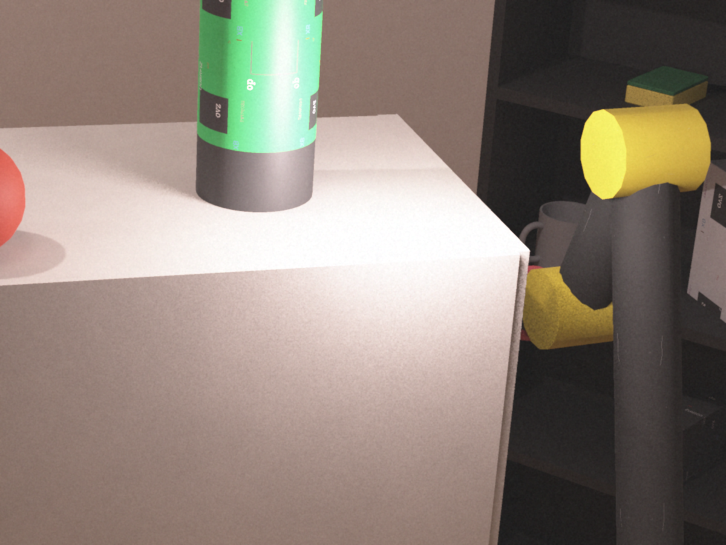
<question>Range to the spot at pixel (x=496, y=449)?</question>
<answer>Roughly 41.9 in.</answer>
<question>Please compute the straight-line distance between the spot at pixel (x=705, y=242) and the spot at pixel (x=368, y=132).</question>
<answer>Roughly 52 in.</answer>
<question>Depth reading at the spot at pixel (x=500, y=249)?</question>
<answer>Roughly 40 in.</answer>
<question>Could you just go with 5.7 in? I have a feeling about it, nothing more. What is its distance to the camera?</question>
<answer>Roughly 40 in.</answer>
